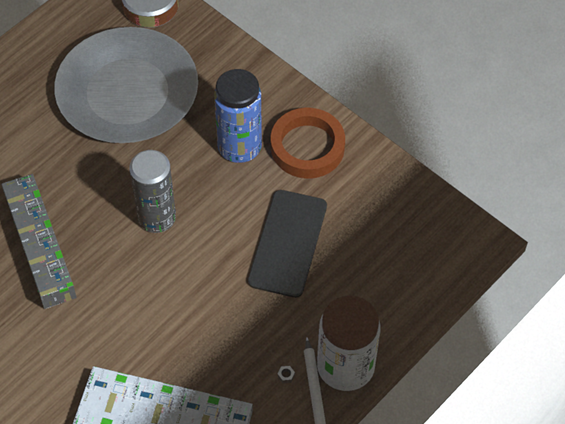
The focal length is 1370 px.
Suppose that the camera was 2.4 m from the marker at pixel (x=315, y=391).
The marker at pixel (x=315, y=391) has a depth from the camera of 2.4 m.
